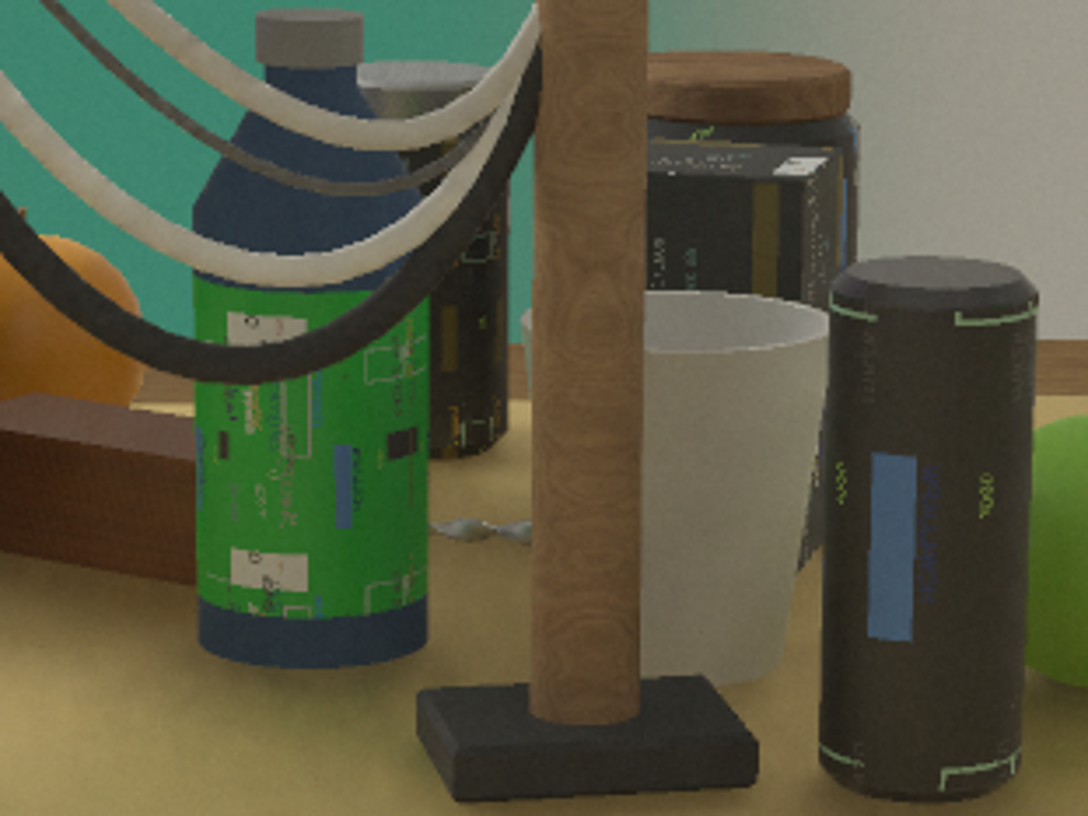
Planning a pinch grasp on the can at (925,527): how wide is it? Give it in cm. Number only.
5.2
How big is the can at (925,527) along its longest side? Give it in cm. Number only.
13.8
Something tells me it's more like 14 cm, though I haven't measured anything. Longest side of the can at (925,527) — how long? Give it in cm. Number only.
13.8
